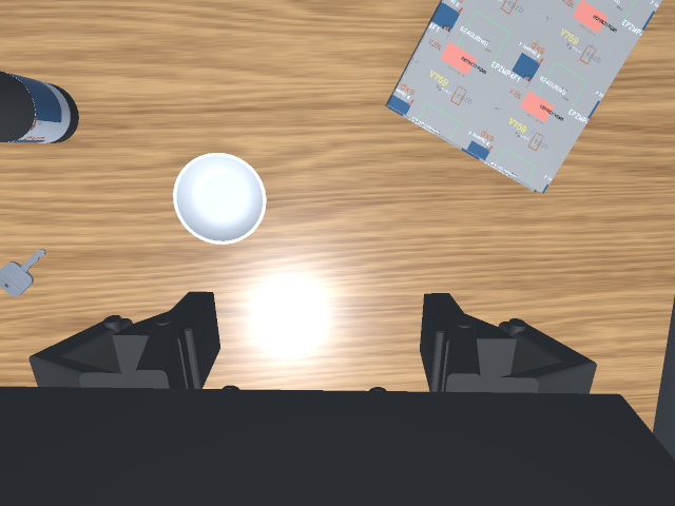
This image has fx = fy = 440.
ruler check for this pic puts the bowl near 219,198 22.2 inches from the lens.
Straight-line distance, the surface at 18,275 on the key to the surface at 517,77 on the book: 26.5 inches.
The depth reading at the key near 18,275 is 22.5 inches.
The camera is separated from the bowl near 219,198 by 22.2 inches.
